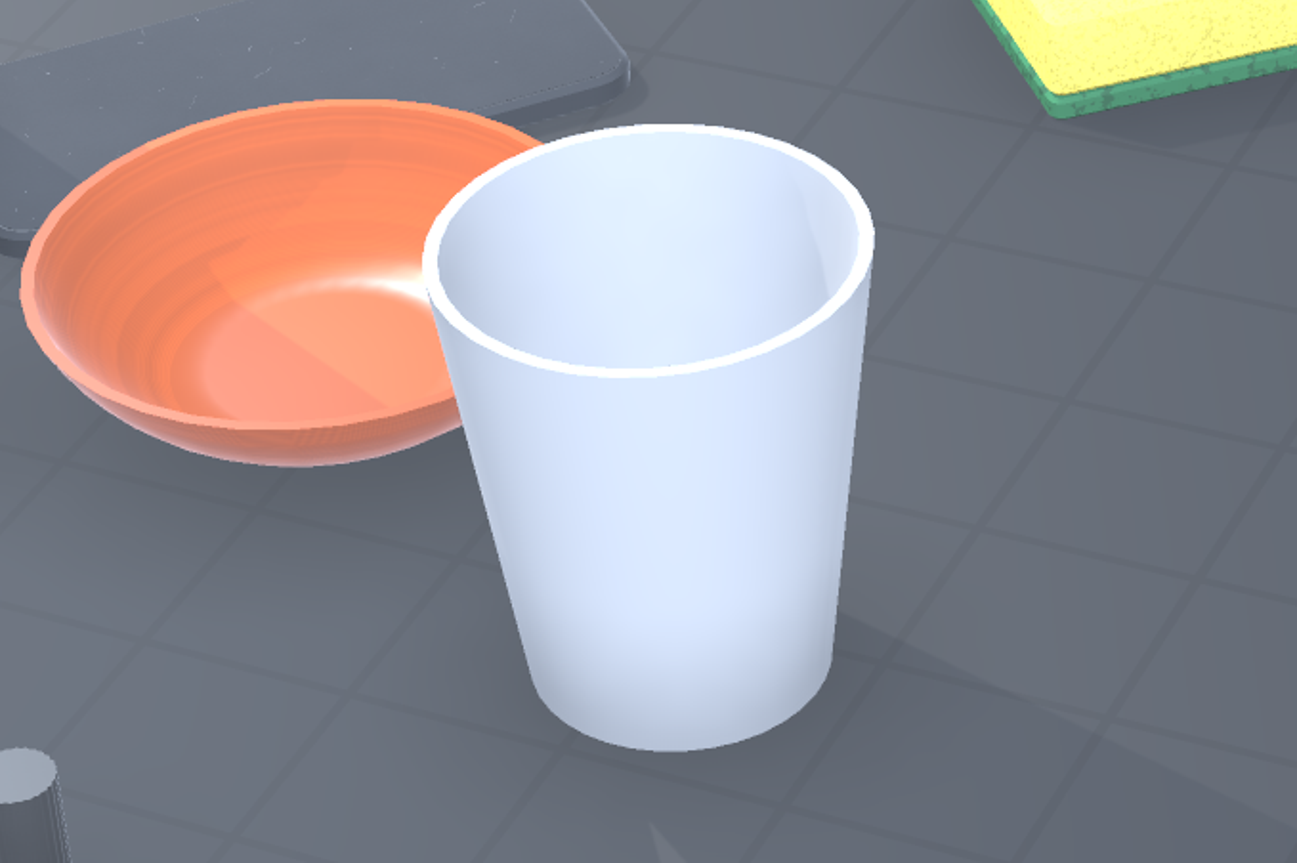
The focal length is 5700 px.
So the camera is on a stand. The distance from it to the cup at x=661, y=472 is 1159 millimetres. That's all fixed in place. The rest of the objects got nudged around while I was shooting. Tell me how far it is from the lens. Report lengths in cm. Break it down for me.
Depth = 115.9 cm (as stated)
So the depth is 115.9 cm.
